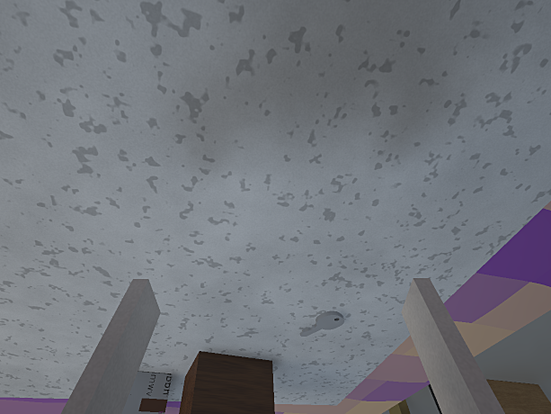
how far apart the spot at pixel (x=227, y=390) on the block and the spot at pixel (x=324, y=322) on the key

9.8 centimeters

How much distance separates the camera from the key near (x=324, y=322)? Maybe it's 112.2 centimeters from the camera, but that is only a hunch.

23 centimeters

